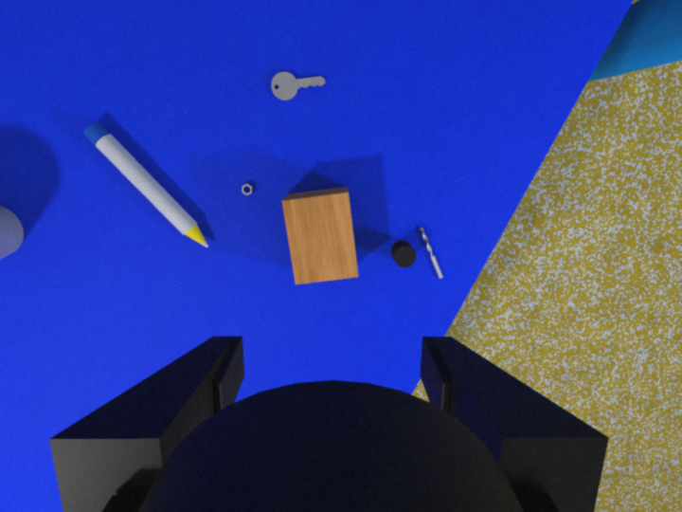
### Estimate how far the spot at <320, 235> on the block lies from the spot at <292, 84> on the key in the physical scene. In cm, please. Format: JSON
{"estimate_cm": 13.7}

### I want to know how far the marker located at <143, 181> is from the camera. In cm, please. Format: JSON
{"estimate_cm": 39.1}

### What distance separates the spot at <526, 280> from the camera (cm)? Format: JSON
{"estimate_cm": 109.5}

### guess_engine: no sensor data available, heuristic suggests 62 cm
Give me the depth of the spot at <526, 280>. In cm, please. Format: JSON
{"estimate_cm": 109.5}

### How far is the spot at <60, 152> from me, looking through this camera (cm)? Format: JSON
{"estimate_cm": 39.9}

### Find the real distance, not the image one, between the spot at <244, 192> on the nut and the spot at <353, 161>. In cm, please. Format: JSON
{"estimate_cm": 10.7}

